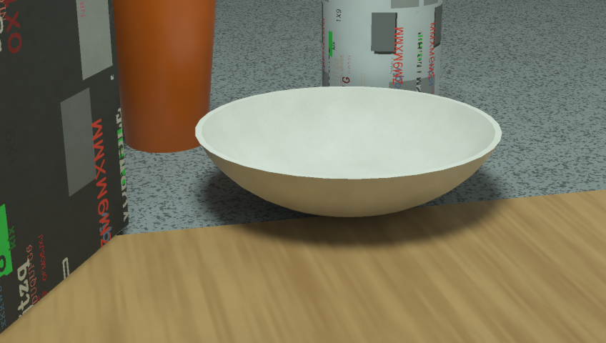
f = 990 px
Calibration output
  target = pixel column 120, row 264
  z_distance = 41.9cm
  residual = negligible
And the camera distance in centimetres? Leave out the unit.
41.9
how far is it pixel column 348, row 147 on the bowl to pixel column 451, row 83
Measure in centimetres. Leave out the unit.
18.7
